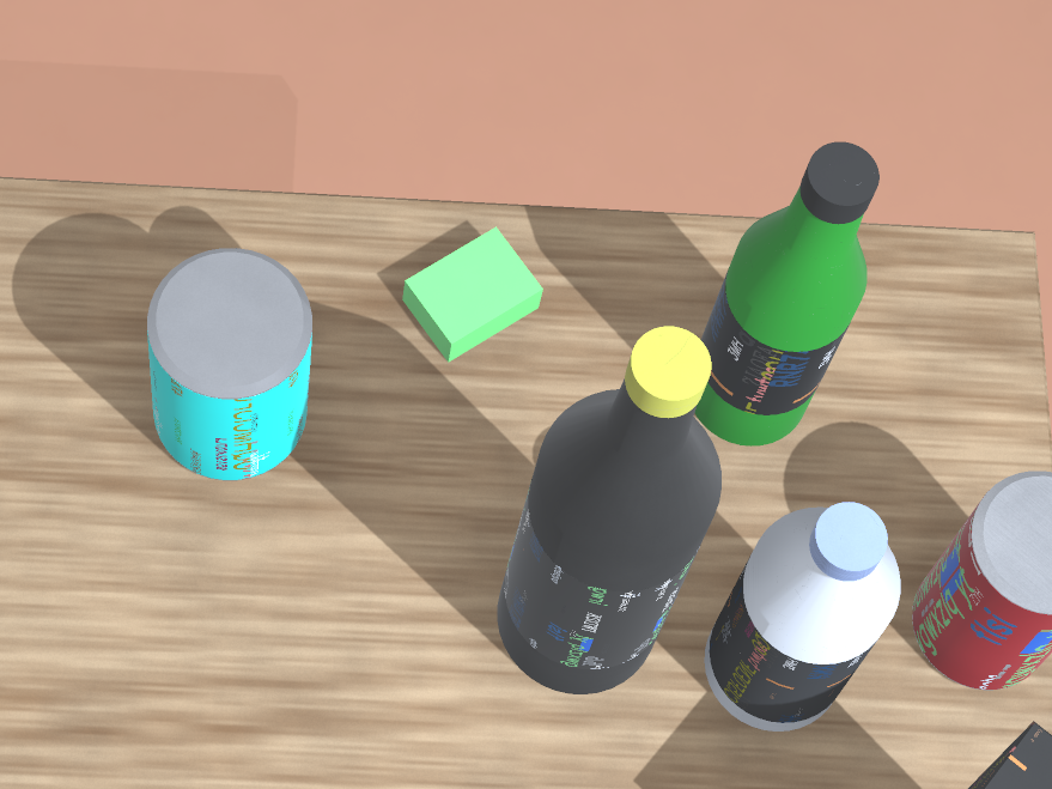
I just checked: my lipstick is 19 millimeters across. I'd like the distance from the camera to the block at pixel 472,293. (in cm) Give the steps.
Actual span ≈ 5.8 cm
Edges: (421, 324), (522, 263)
Span in pixels = √((522 - 421)² + (324 - 263)²) = 118 px
Focal length ≈ 2670 px
Distance from the camera = focal length × actual span / span in pixels = 2670 × 5.8 / 118 = 131.2 cm
